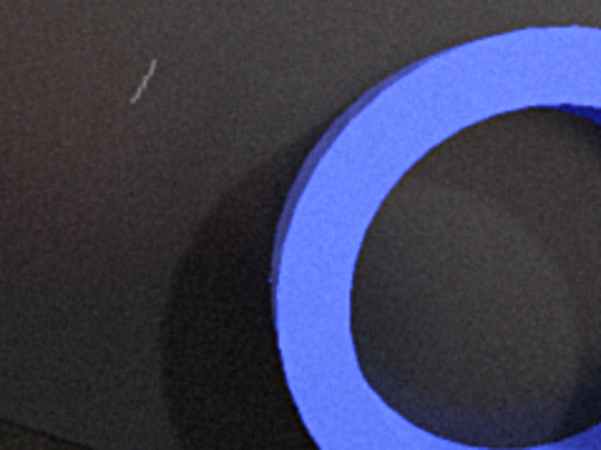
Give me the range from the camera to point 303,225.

0.175 metres

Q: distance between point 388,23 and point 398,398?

0.081 metres

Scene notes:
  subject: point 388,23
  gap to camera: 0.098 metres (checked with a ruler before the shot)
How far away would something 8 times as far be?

0.784 metres

